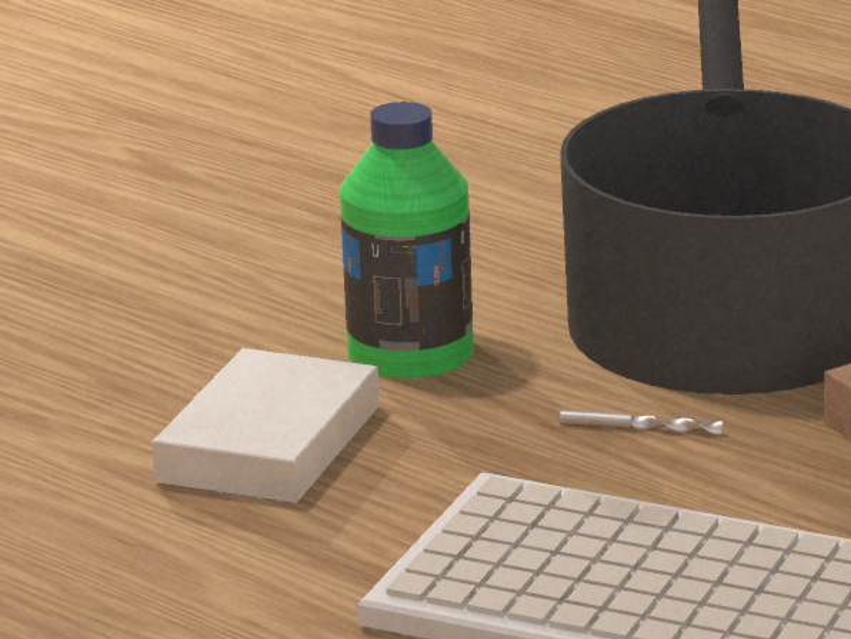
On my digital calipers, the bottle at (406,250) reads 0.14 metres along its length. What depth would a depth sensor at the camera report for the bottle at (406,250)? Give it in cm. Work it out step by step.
Real size = 14.0 cm, as given
Opposite edges: (400, 102), (410, 377)
Size in pixels = sqrt((410 - 400)^2 + (377 - 102)^2) = 275 px
Focal length ≈ 3380 px
Depth = focal length * real size / size in pixels = 3380 * 14.0 / 275 = 172.1 cm
